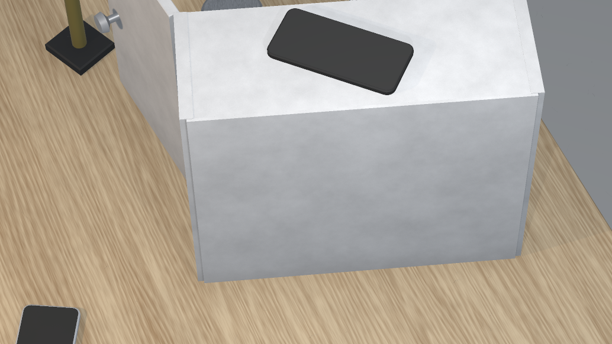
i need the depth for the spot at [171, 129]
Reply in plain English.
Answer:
That's 8 feet.
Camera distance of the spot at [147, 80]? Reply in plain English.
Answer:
I'd say 8 feet.
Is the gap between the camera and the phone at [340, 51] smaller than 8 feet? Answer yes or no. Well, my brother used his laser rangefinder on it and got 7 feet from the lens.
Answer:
yes
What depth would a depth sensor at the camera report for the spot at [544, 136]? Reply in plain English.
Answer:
That's 8 feet.
